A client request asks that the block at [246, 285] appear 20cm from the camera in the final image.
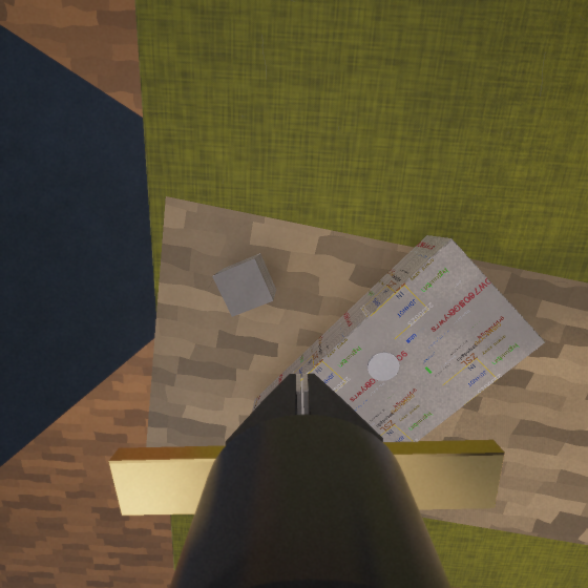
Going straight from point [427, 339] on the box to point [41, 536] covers 230.4cm.
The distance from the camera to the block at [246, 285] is 19.7cm.
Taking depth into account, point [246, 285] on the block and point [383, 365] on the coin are 11.3cm apart.
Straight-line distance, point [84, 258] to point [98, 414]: 106cm.
